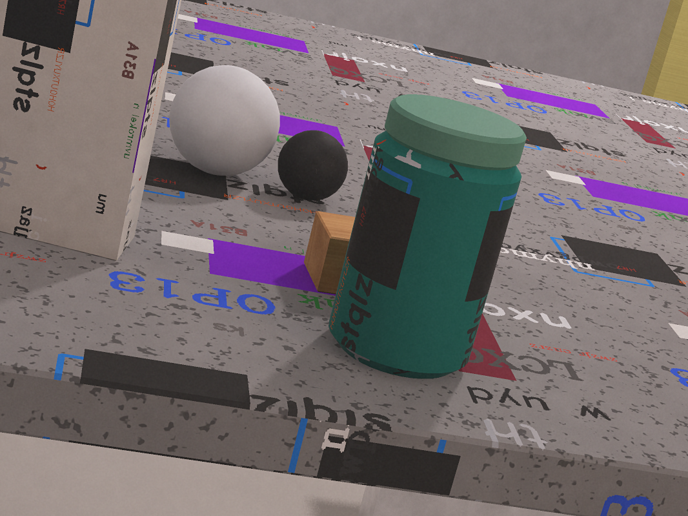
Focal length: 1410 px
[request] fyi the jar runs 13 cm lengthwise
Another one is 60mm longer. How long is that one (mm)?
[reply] It works out to 190mm.
